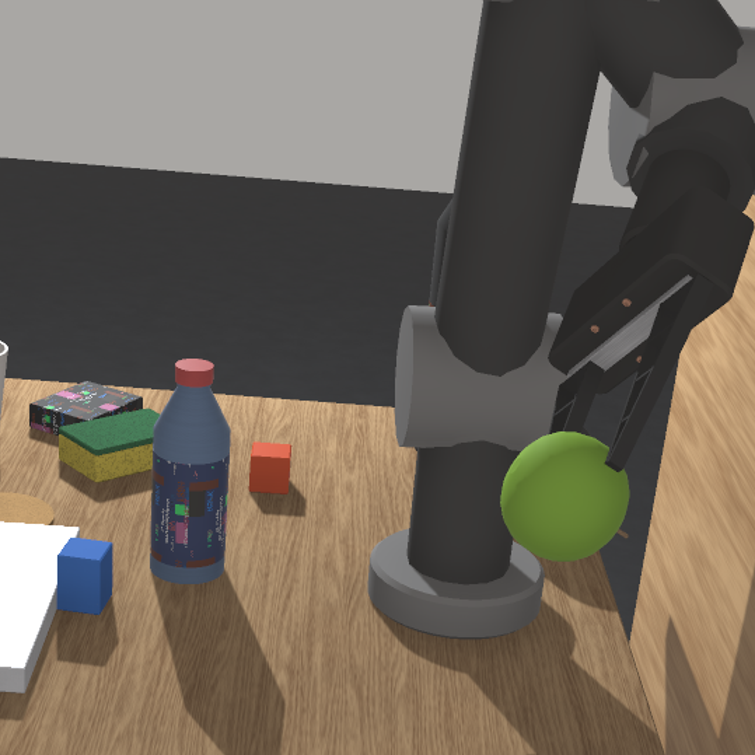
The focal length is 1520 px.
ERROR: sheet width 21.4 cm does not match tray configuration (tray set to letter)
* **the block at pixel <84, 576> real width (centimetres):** 4.1
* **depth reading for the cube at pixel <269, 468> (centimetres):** 139.6
